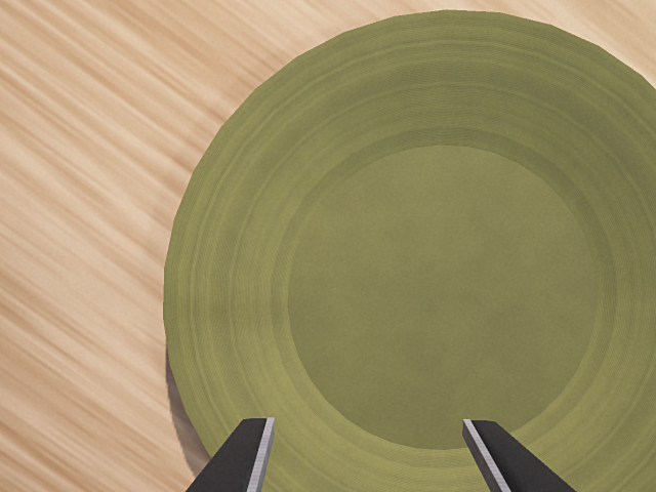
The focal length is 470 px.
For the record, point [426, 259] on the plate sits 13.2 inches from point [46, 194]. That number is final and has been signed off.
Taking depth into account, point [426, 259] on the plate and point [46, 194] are 13.2 inches apart.
